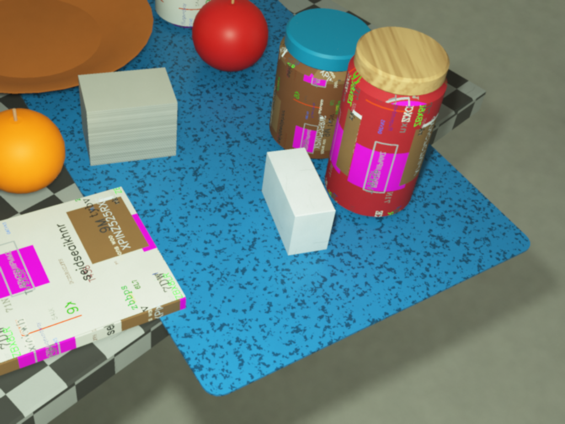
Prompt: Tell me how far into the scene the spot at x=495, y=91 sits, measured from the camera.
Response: 2.143 meters.

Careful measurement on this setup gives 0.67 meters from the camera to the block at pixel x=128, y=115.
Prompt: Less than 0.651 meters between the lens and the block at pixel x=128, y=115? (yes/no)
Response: No.

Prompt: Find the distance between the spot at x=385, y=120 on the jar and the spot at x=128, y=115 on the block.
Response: 0.216 meters.

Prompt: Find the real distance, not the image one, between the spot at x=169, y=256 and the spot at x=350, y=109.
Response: 0.184 meters.

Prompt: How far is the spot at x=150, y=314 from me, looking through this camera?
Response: 0.585 meters.

